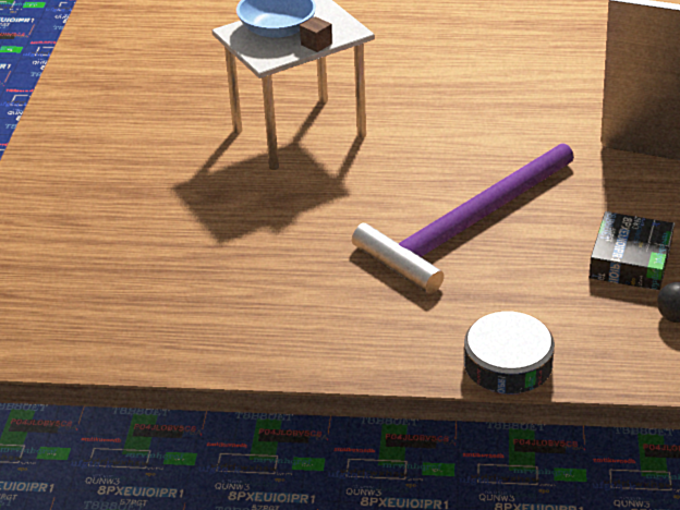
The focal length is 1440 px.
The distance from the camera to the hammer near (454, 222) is 1.51 m.
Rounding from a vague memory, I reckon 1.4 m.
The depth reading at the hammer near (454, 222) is 1.51 m.
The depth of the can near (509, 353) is 1.33 m.
